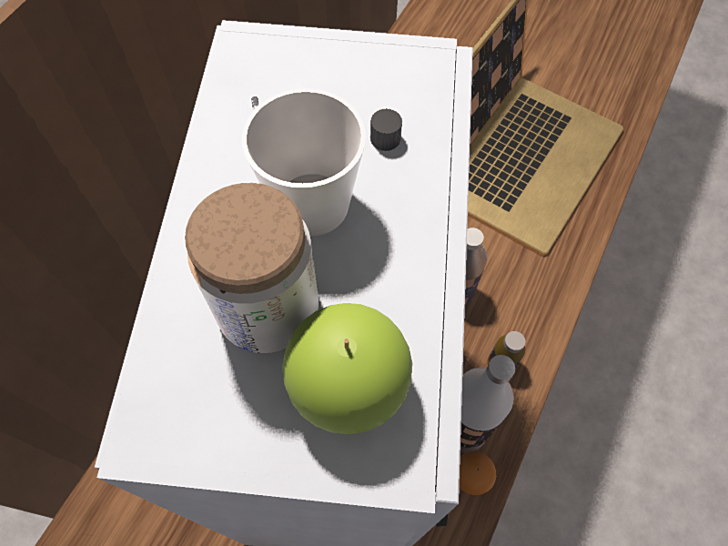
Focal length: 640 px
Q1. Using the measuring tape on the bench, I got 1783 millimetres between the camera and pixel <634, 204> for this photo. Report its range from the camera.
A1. Along the camera's viewing axis, pixel <634, 204> is 1783 millimetres out.

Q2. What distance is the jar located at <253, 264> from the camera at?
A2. The distance from the camera to the jar located at <253, 264> is 285 millimetres.

